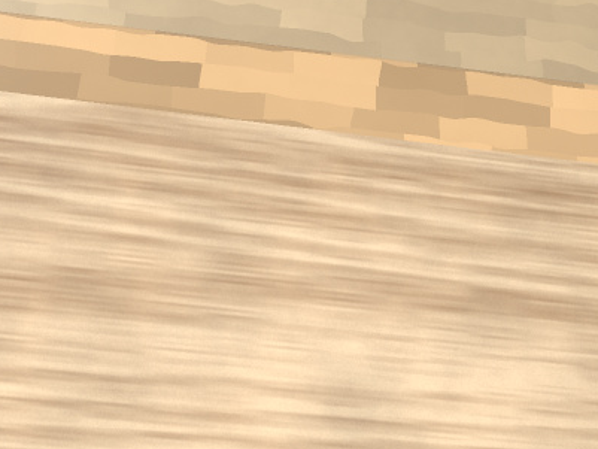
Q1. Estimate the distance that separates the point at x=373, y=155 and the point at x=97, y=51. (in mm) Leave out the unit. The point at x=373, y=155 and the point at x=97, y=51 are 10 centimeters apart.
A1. 100

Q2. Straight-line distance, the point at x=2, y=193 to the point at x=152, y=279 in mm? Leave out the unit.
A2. 55

